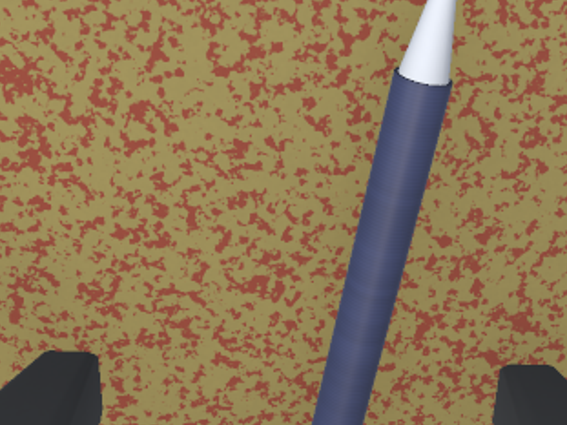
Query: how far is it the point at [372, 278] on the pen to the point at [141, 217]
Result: 0.035 m
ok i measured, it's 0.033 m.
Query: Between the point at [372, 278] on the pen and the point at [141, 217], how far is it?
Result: 0.033 m
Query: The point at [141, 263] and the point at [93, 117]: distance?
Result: 0.023 m
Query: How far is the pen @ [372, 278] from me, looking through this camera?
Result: 0.107 m
